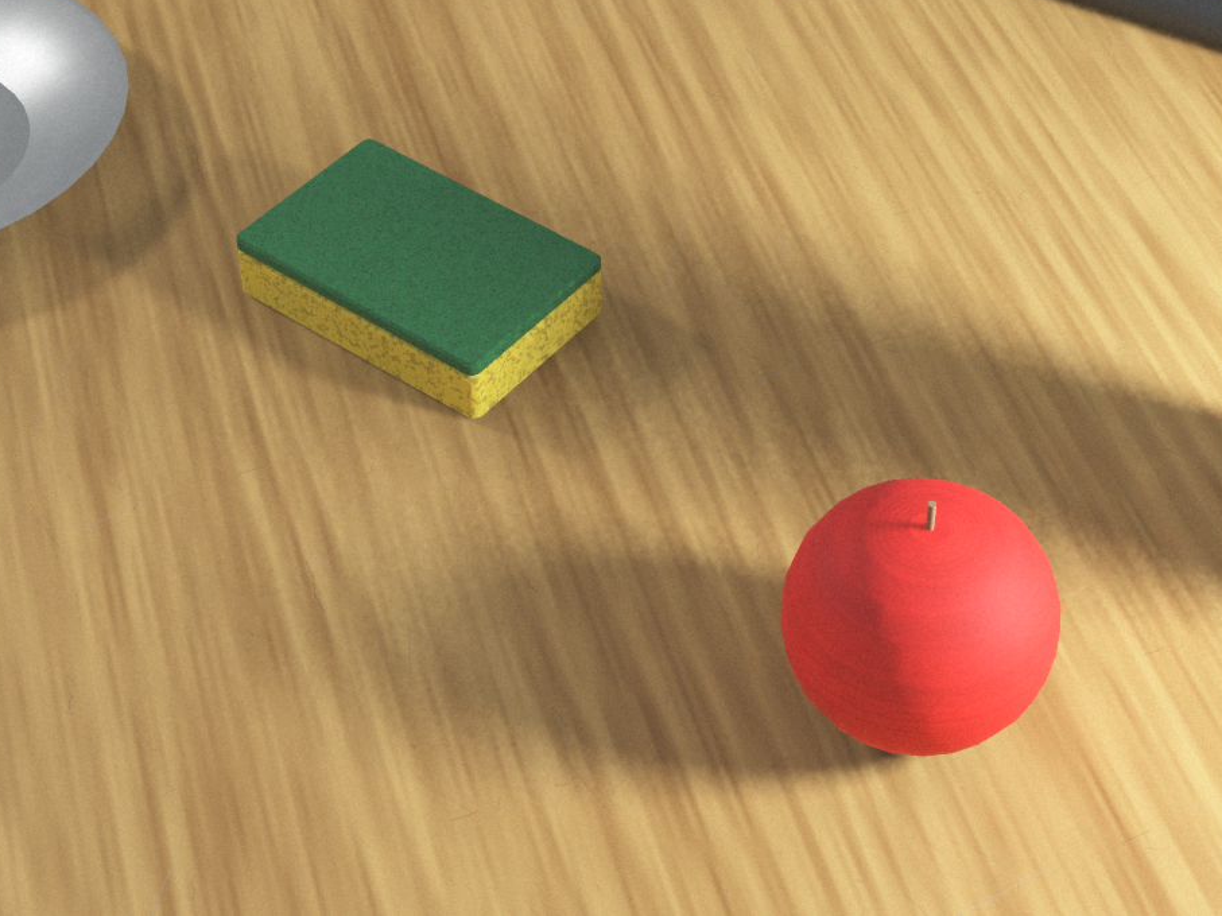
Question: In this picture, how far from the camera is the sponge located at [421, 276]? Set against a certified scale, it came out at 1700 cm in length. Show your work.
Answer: 1700 cm can't be right, so I'll go by the picture.
Real size ≈ 11.5 cm
Edges: (287, 198), (557, 349)
Size in the image = sqrt((557 - 287)^2 + (349 - 198)^2) = 309 px
Focal length ≈ 2690 px
Distance from the camera = focal length * real size / size in the image = 2690 * 11.5 / 309 = 100.1 cm
